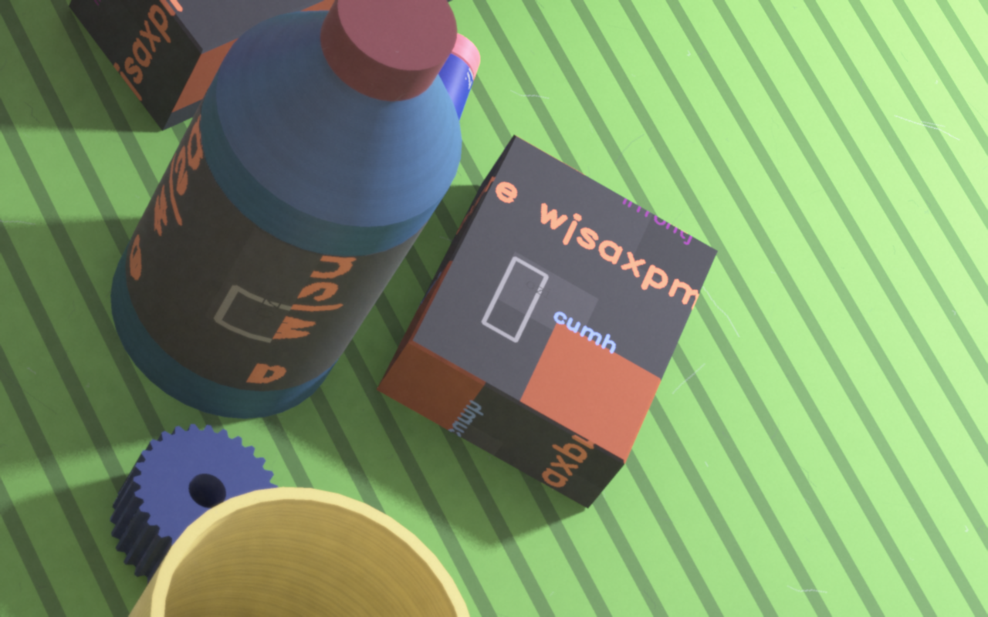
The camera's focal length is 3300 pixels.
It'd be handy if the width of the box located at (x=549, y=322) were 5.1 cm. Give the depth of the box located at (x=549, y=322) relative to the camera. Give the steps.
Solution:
True span ~ 6.7 cm
Edge pixels: (442, 260), (659, 382)
Span in the image = sqrt((659 - 442)**2 + (382 - 260)**2) = 249 px
Depth = focal length * true span / span in the image = 3300 * 6.7 / 249 = 88.8 cm
